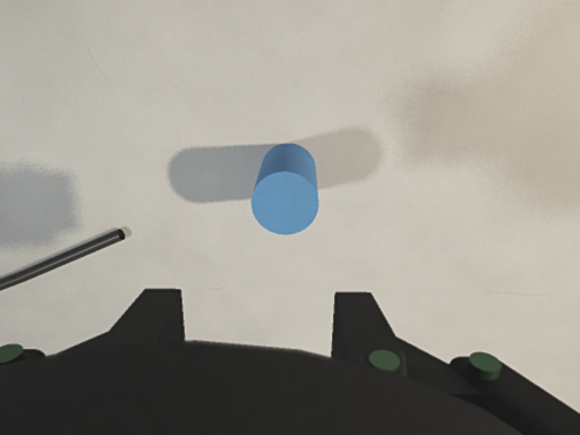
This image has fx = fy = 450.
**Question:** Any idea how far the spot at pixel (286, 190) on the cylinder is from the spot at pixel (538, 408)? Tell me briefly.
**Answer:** Straight line: 4.1 in.

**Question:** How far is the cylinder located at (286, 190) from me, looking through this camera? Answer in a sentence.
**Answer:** I'd estimate 6 in.

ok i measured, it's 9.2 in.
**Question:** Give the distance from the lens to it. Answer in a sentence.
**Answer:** The depth is 9.2 in.

